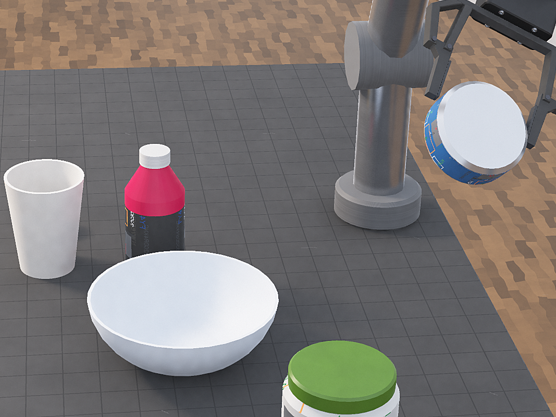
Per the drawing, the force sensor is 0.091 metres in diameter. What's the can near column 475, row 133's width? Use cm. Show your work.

Distance ~ 123.6 cm
Endpoints: (436, 164), (514, 102)
Span in the image = sqrt((514 - 436)**2 + (164 - 102)**2) = 100 px
Focal length ~ 1450 px
Real span = distance * span in the image / focal length = 123.6 * 100 / 1450 = 8.5 cm
